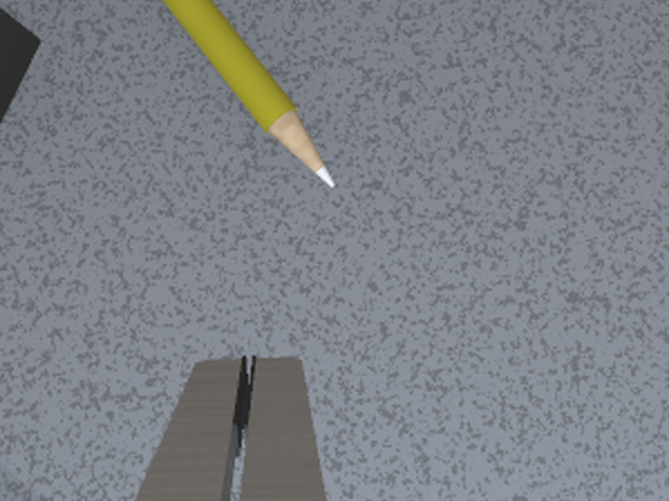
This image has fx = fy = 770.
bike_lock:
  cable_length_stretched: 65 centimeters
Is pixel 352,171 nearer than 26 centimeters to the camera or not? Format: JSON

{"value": false}

